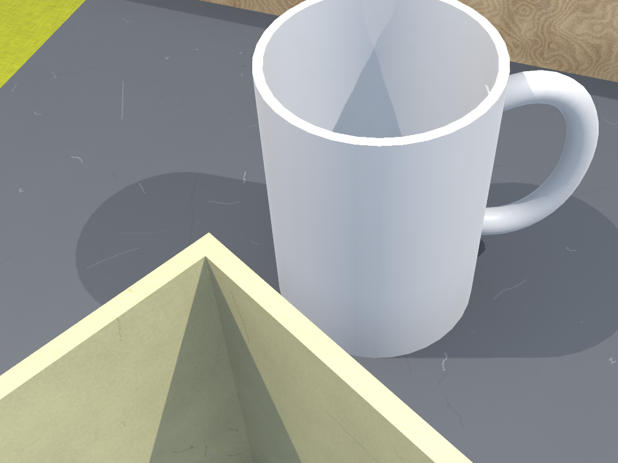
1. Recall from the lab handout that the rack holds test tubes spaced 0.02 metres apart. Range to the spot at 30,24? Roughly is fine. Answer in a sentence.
I'd estimate 2.06 metres.
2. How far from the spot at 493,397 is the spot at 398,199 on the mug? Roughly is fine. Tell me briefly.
0.09 metres
